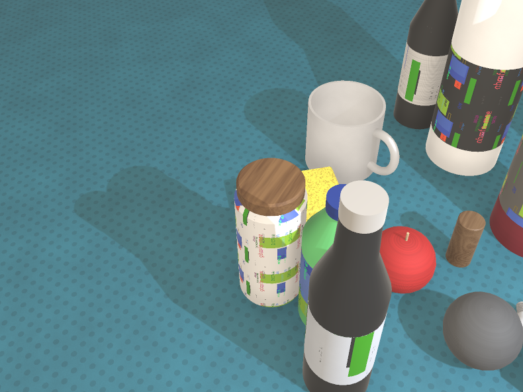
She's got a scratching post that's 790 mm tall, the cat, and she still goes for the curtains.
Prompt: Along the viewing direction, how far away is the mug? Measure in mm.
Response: 632

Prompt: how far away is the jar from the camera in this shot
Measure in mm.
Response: 468

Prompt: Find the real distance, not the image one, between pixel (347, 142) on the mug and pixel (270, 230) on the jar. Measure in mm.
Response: 203

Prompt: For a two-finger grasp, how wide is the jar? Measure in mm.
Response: 58

